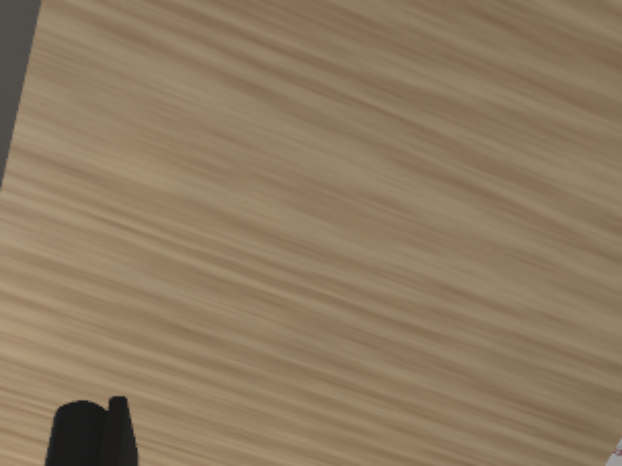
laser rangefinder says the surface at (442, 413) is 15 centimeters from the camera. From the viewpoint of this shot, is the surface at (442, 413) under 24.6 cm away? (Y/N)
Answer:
Y
